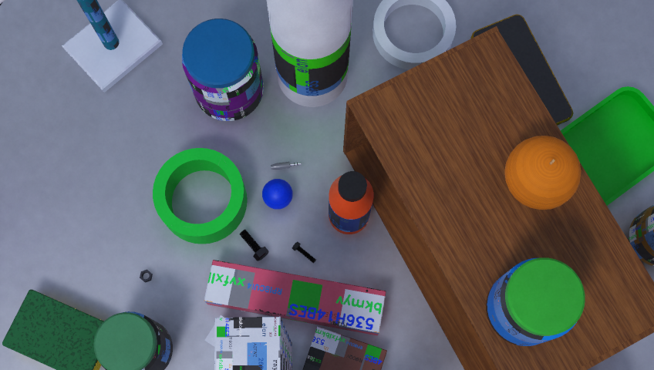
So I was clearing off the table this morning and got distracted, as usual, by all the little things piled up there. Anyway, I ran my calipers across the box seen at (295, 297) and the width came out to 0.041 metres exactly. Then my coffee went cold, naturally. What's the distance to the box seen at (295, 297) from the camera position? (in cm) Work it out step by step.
Actual size = 4.1 cm (as stated)
Edge pixels: (291, 319), (299, 275)
Apparent size = √((299 − 291)² + (319 − 275)²) = 45 px
Focal length ≈ 910 px
Distance from the camera = focal length × actual size ÷ apparent size = 910 × 4.1 ÷ 45 = 82.9 cm
